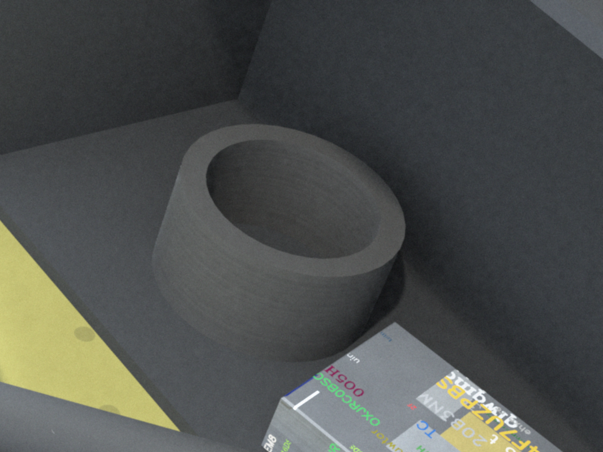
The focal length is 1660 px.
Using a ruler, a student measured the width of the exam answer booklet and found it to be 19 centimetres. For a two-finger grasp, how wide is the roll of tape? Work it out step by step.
Depth ≈ 68.3 cm
Edge pixels: (170, 198), (381, 289)
Apparent size = √((381 − 170)² + (289 − 198)²) = 230 px
True size = depth × apparent size / focal length = 68.3 × 230 / 1660 = 9.5 cm
